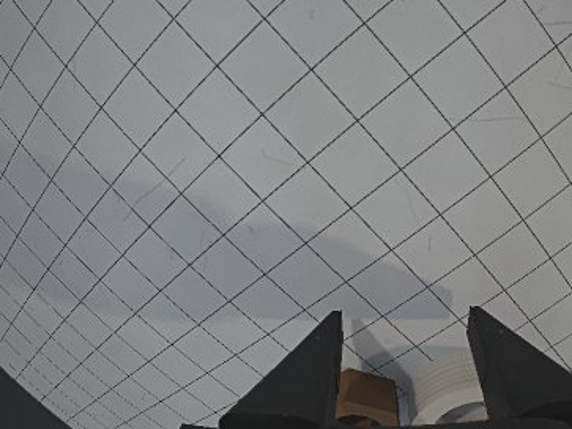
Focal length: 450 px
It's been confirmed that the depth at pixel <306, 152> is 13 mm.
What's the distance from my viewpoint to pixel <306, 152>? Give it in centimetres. That 13 mm doesn't fit this picture. I'd estimate 12.6 centimetres.
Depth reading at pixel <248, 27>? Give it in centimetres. It's 11.3 centimetres away.
